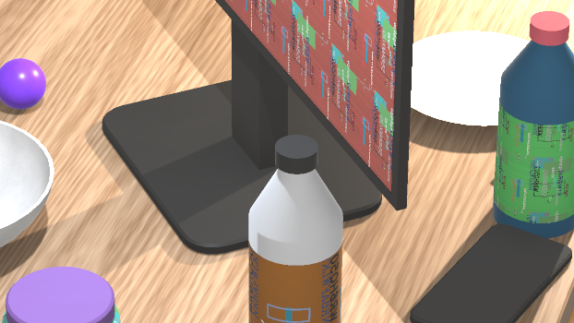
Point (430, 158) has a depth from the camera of 6.8 ft.
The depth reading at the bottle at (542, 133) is 6.4 ft.
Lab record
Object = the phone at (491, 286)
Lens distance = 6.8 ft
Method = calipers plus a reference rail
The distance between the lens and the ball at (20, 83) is 7.5 ft.
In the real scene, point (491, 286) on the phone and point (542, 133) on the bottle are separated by 0.4 ft, point to point.
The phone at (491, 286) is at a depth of 6.8 ft.
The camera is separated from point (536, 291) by 6.8 ft.
